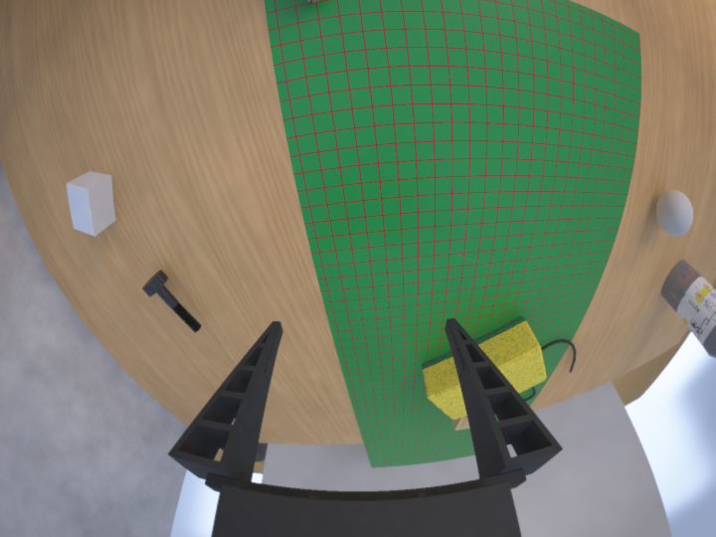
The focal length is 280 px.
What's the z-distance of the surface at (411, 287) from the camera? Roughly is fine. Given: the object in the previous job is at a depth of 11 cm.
21 cm
